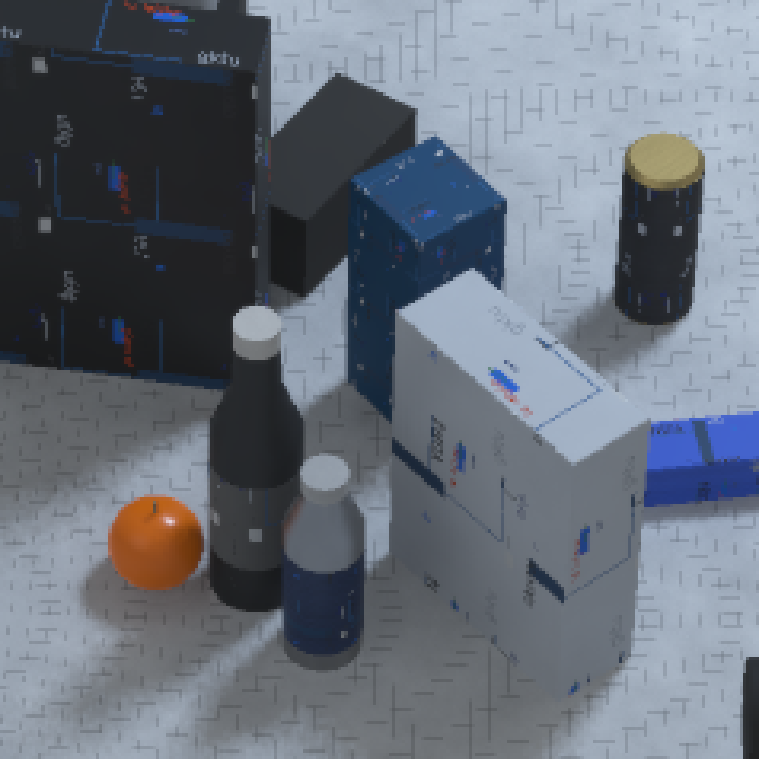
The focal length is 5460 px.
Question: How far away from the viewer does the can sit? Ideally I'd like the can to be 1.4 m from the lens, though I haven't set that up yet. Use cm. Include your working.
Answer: Physical size ≈ 5.0 cm
Endpoints: (619, 226), (695, 232)
Size in the image = √((695 − 619)² + (232 − 226)²) = 76 px
Distance = focal length × physical size / size in the image = 5460 × 5.0 / 76 = 359.2 cm
